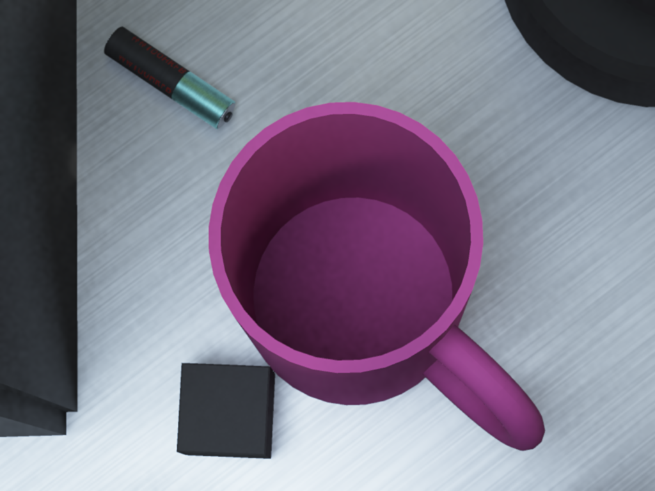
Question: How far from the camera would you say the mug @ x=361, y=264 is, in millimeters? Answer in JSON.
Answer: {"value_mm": 527}

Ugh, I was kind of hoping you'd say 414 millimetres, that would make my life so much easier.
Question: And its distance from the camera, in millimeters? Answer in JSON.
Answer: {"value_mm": 527}

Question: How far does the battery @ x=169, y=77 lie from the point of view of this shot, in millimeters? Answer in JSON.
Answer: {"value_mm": 532}

